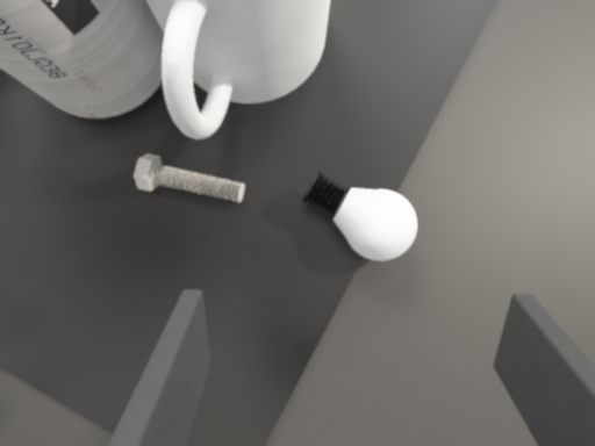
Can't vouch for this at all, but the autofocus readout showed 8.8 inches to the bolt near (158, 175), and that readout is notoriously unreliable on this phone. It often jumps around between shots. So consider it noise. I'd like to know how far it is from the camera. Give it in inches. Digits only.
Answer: 7.6
